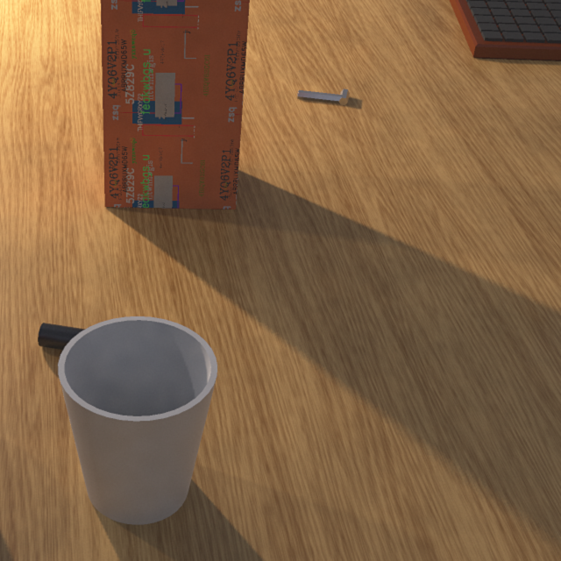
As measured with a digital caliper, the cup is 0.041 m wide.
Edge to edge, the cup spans 0.041 m.
